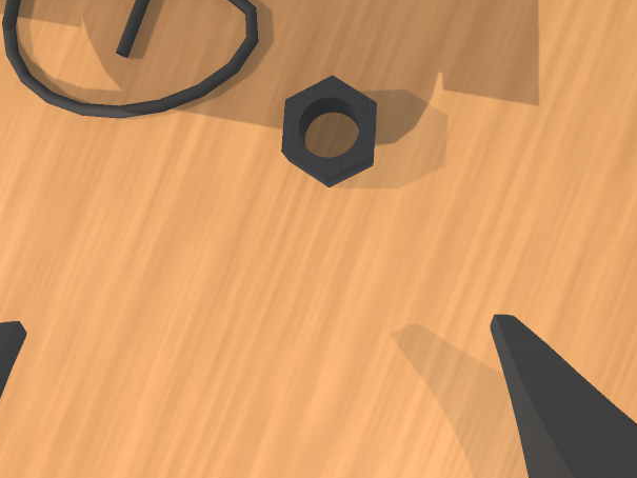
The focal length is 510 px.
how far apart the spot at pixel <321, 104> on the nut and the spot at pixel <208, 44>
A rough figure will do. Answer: ~4 cm
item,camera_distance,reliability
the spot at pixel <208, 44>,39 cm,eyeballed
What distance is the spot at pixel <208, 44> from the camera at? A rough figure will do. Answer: ~16 cm
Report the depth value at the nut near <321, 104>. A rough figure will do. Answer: ~15 cm
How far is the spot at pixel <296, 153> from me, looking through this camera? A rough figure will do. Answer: ~14 cm
